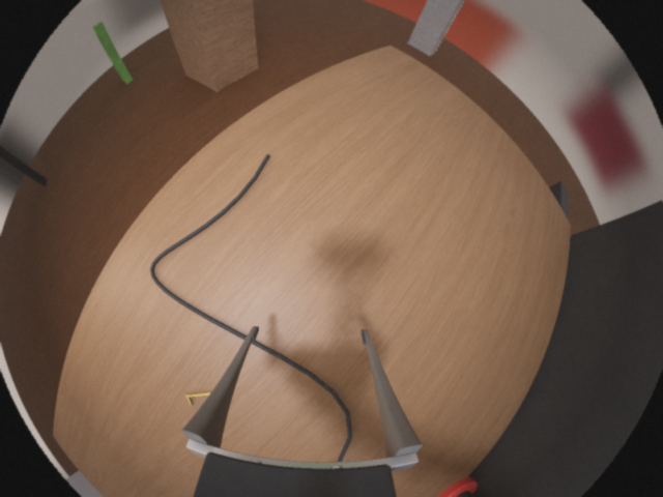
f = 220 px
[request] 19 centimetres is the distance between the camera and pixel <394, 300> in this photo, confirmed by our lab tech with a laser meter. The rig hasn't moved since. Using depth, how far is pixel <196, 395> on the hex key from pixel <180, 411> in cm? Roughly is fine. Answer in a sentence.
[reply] It comes to 4 centimetres.
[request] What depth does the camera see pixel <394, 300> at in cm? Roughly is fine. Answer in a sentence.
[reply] The depth is 19 centimetres.
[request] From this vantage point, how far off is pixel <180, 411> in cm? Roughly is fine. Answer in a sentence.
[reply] That's 14 centimetres.
